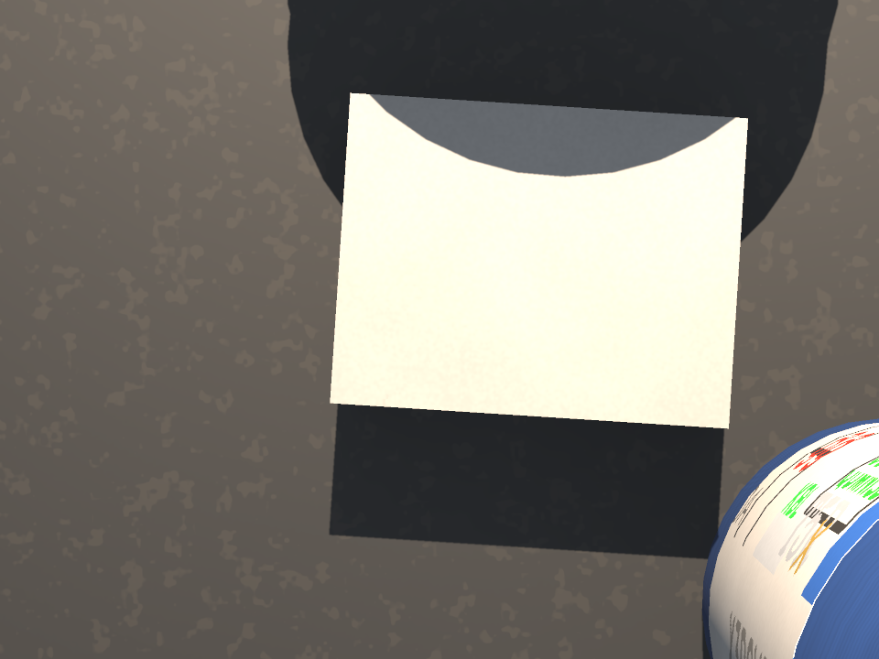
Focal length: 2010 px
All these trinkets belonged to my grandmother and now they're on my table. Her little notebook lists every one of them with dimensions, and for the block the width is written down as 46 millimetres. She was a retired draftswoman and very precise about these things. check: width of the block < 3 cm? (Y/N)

N

